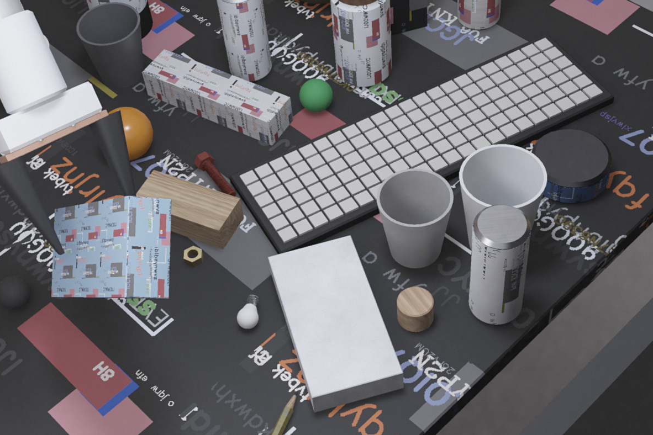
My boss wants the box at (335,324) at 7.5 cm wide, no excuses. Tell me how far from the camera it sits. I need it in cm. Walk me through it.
Real size: about 9.2 cm
Edges: (290, 336), (378, 309)
Apparent size = sqrt((378 - 290)^2 + (336 - 309)^2) = 92 px
Focal length: about 1100 px
Distance = focal length * real size / apparent size = 1100 * 9.2 / 92 = 110.0 cm
